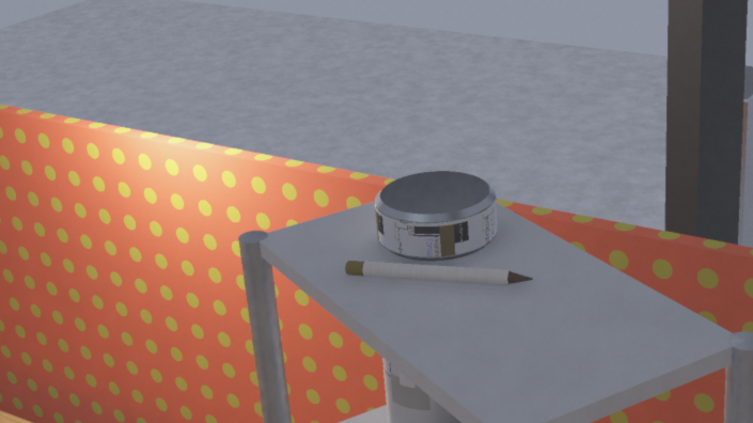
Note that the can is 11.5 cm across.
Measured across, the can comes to 11.5 cm.
